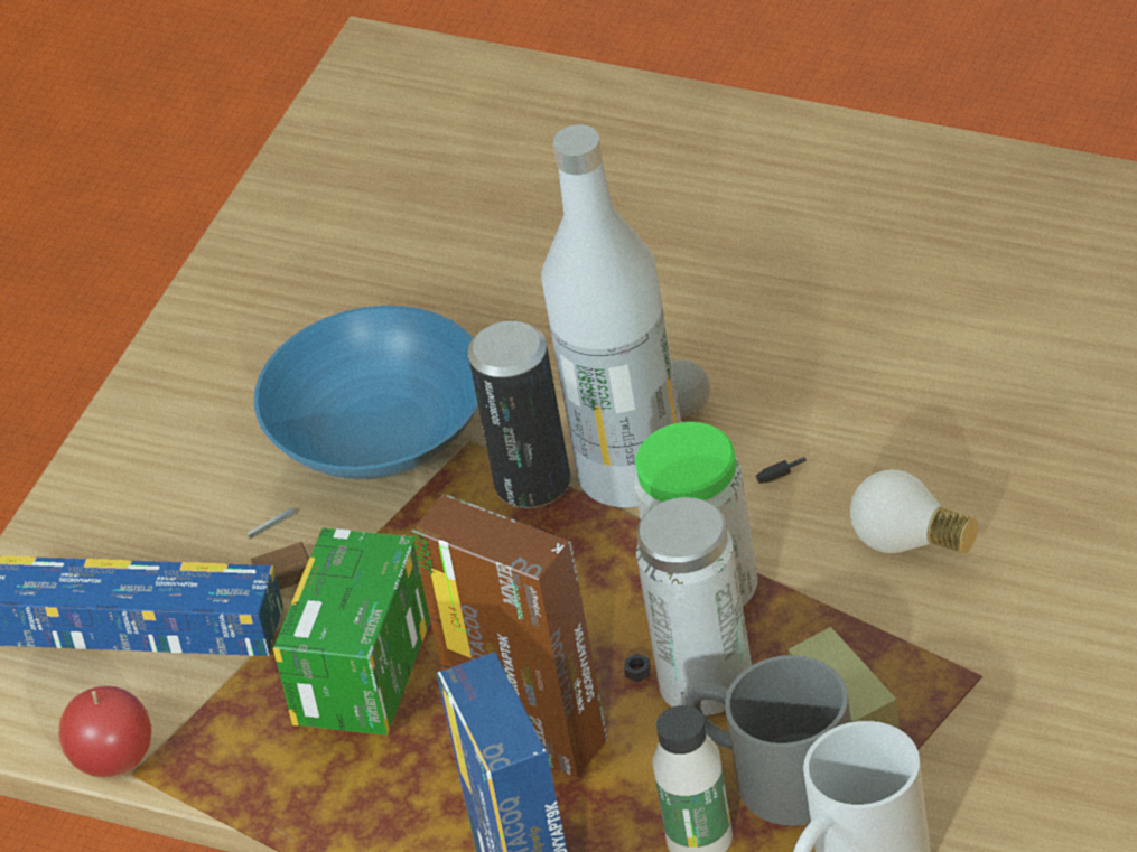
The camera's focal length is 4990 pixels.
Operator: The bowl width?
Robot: 0.5 feet
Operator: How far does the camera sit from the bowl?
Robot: 11.5 feet
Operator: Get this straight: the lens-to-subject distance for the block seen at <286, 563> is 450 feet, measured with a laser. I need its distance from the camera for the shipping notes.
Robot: 450 feet can't be right. It looks like about 11.1 feet.
